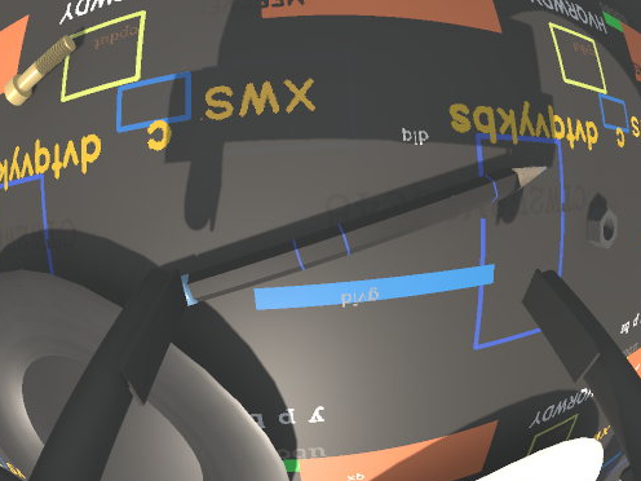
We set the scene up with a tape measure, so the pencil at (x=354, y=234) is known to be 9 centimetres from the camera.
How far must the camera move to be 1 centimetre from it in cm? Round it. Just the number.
8
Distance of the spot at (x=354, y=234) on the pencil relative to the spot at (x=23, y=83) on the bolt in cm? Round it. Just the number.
14
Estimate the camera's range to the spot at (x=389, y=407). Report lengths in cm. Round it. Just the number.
11
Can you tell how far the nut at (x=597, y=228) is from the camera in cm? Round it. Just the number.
10
